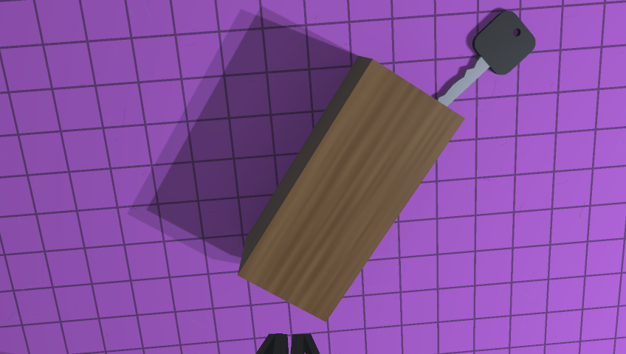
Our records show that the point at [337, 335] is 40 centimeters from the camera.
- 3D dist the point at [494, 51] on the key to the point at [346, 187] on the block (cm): 14
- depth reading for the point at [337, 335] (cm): 40
